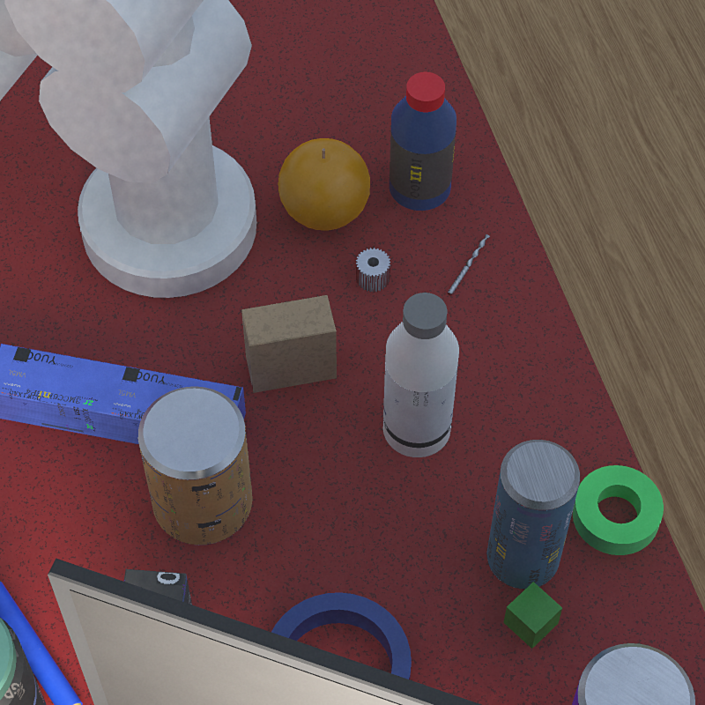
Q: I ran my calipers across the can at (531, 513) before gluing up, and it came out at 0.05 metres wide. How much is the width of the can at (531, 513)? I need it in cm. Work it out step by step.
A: True size = 5.0 cm (your figure)
There's nothing to calculate: the width is 5.0 cm.
